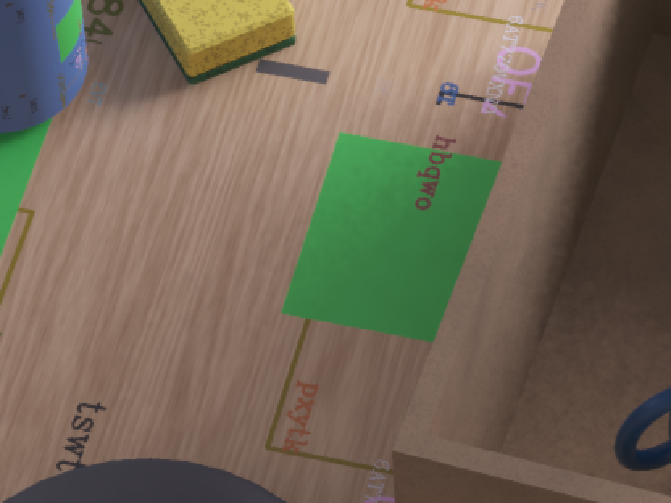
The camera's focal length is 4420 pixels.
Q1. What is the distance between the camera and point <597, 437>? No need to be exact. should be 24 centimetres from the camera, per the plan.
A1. 212 centimetres

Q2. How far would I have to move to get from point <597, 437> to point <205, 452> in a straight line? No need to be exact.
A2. 19 centimetres

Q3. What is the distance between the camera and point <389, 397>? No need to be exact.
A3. 214 centimetres

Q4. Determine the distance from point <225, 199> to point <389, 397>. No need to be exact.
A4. 15 centimetres

